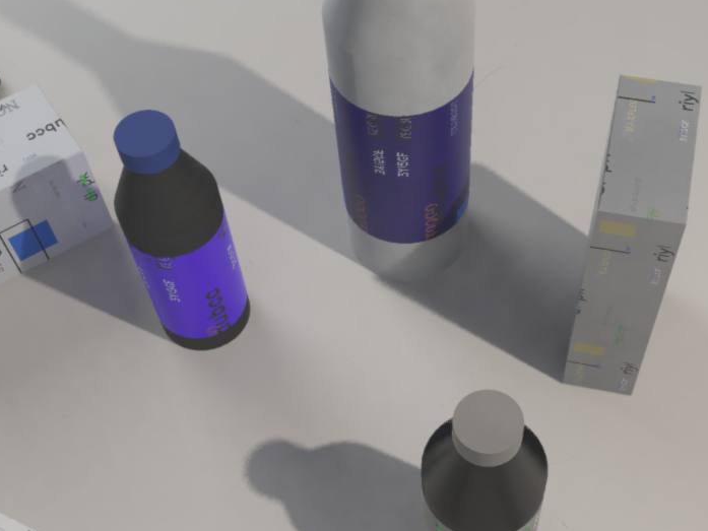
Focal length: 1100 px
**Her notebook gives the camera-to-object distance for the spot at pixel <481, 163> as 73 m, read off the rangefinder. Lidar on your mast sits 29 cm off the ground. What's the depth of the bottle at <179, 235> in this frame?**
Approximately 57.1 cm.

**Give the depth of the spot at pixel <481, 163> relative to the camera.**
Roughly 73.2 cm. The 73 m figure must have the wrong number or unit.

